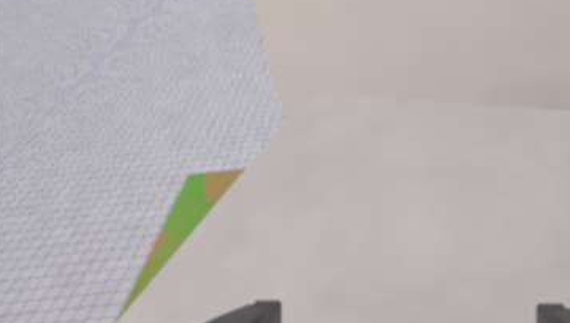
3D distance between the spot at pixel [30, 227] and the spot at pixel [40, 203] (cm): 12.5
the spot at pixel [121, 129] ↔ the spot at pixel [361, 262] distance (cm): 228.1
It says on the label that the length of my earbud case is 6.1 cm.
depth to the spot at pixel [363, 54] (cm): 67.3
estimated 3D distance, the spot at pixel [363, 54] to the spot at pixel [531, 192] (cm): 39.3
